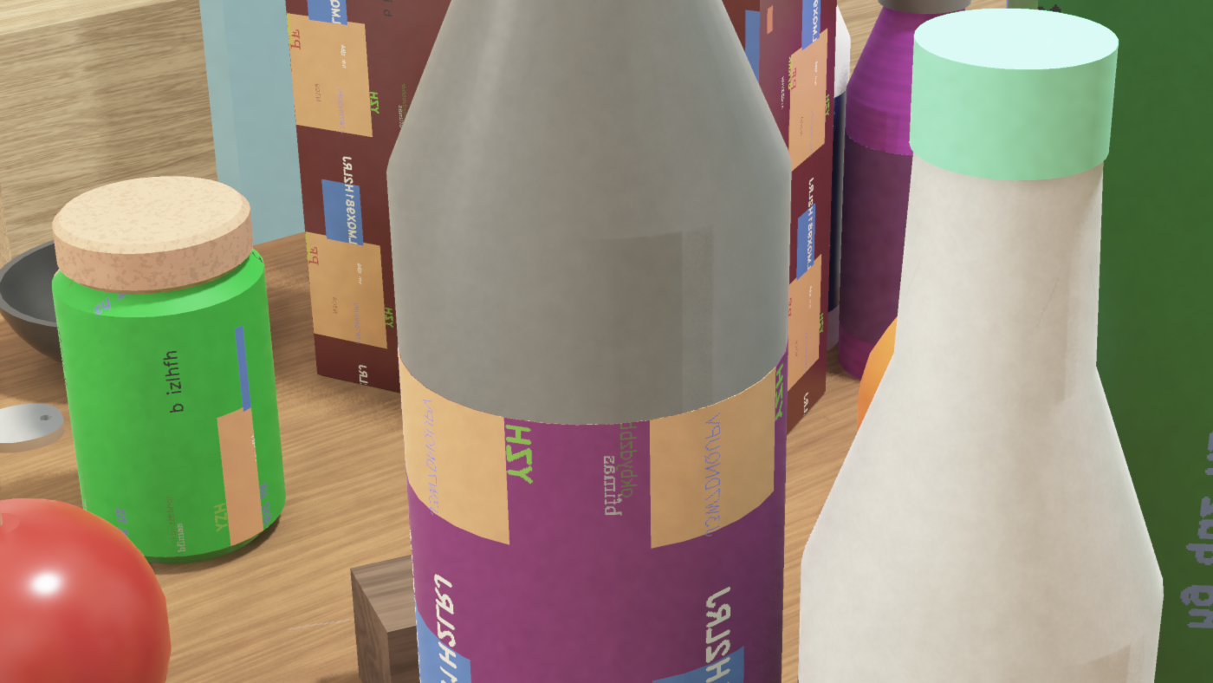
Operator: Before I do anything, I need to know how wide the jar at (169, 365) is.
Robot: Around 6 centimetres.
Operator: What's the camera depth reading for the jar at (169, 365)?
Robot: Around 60 centimetres.
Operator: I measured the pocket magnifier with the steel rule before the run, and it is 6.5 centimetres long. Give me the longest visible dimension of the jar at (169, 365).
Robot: Around 11 centimetres.
